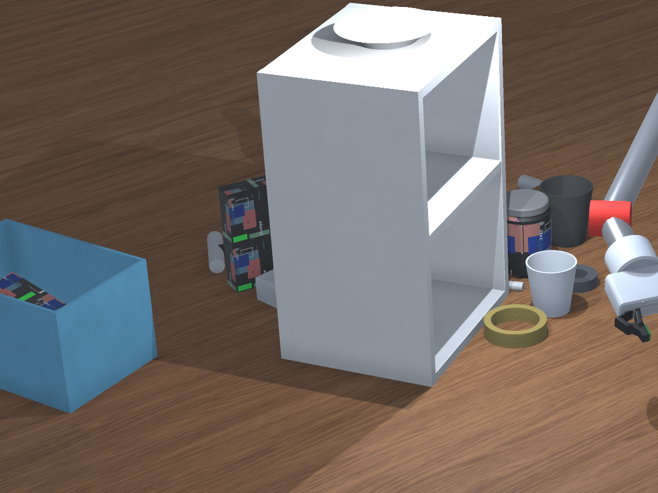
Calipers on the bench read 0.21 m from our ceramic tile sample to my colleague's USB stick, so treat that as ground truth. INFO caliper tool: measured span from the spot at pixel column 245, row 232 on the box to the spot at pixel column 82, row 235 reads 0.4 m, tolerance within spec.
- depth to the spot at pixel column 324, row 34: 2.9 m
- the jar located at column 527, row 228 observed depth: 3.1 m
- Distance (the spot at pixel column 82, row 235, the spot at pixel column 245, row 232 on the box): 0.4 m
